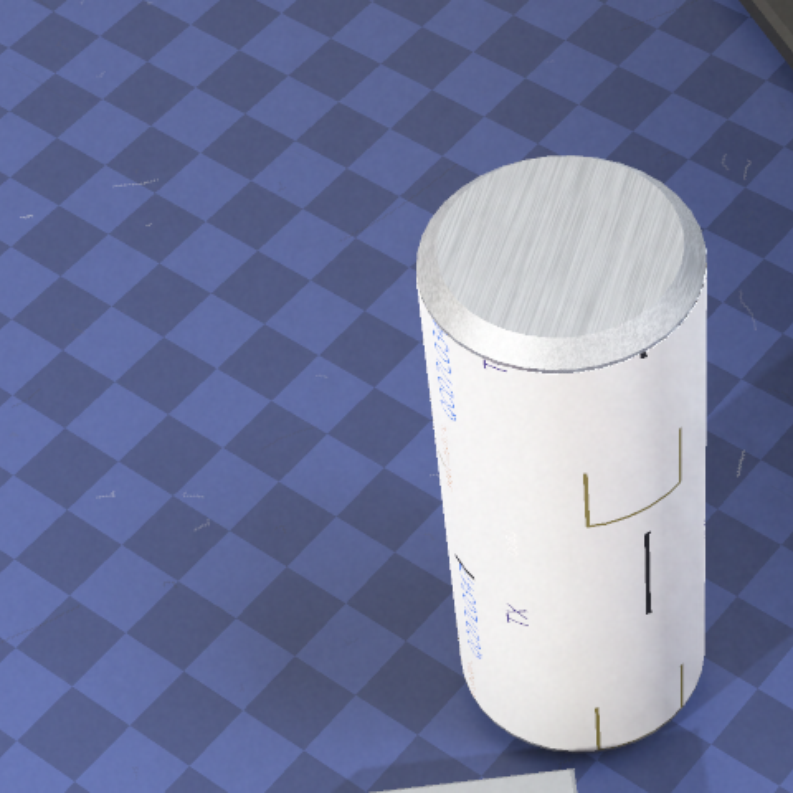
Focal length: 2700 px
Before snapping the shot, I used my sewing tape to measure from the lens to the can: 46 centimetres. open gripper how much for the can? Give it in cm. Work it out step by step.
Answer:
Depth ≈ 46.0 cm (from the question)
Opposite edges: (436, 454), (704, 454)
Span in the image = 704 - 436 = 268 px
True span = depth * span in the image / focal length = 46.0 * 268 / 2700 = 4.6 cm
